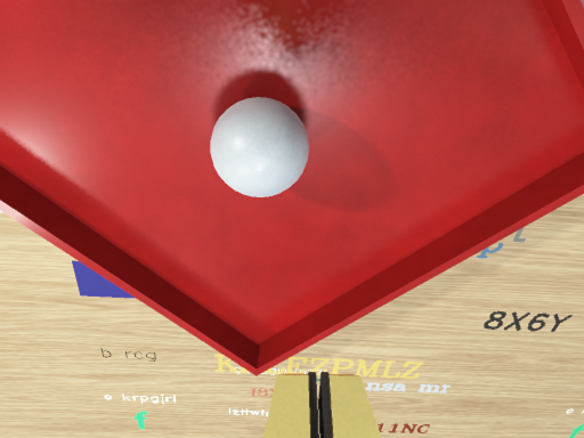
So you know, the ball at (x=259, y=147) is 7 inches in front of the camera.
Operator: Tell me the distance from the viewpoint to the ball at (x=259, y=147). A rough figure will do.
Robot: 7 inches
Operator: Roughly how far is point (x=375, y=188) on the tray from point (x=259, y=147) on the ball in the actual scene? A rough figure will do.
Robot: 3 inches
